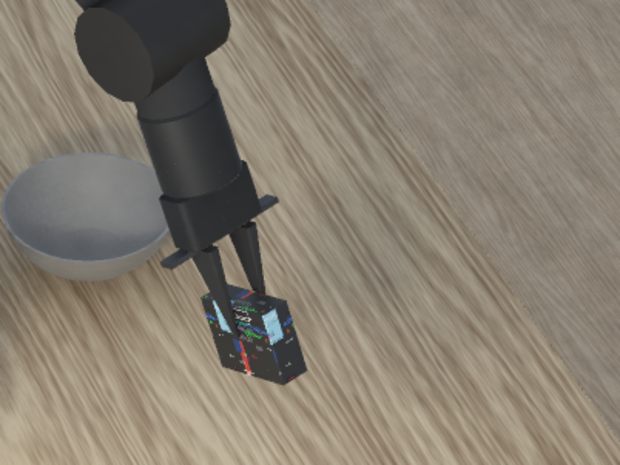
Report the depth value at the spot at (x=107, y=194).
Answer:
about 4.23 metres
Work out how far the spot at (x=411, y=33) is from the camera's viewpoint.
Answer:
about 6.05 metres
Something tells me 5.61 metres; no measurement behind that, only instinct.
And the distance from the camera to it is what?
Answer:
about 6.05 metres
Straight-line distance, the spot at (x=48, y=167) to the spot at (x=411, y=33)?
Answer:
about 1.9 metres
